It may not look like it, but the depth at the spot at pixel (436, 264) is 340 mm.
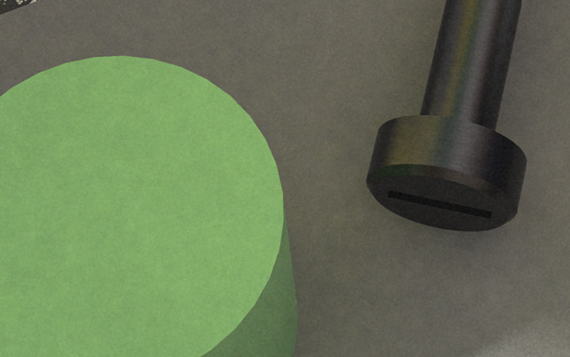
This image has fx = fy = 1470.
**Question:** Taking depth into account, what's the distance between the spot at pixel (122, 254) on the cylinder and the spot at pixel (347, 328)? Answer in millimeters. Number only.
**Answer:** 82

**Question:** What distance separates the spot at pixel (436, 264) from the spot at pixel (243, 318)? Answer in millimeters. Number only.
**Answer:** 87

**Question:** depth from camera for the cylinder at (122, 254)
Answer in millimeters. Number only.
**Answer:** 269

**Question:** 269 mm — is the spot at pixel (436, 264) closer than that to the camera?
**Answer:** No

